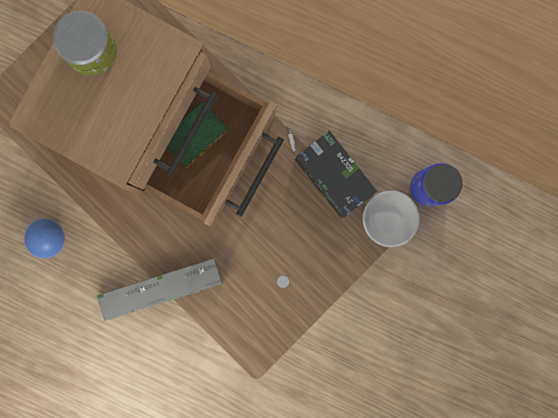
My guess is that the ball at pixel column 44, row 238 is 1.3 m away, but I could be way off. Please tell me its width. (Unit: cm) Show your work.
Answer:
Depth ≈ 178.0 cm
Edges: (30, 252), (58, 224)
Span in the image = √((58 - 30)² + (252 - 224)²) = 40 px
Focal length ≈ 1090 px
True span = depth × span in the image / focal length = 178.0 × 40 / 1090 = 6.5 cm
